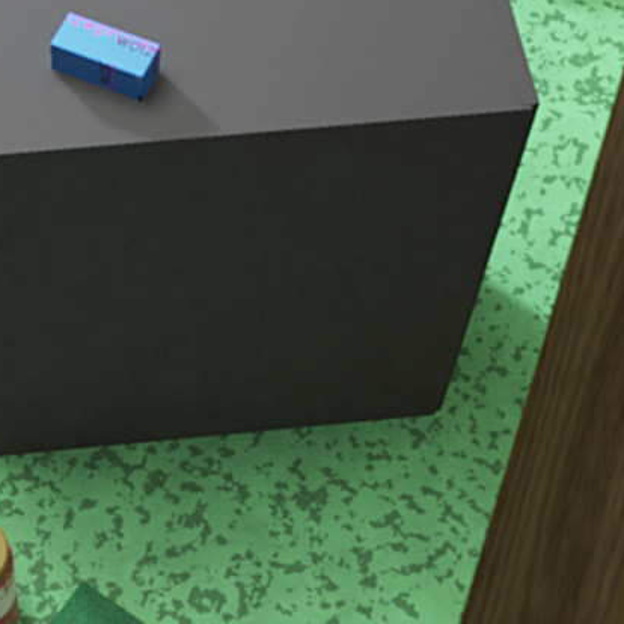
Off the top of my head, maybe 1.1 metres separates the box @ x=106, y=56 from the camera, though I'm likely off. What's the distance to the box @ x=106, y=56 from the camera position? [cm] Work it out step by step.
Actual size ≈ 3.7 cm
Edges: (95, 83), (114, 29)
Size in pixels = √((114 − 95)² + (83 − 29)²) = 57 px
Focal length ≈ 1830 px
Depth = focal length × actual size / size in pixels = 1830 × 3.7 / 57 = 118.8 cm
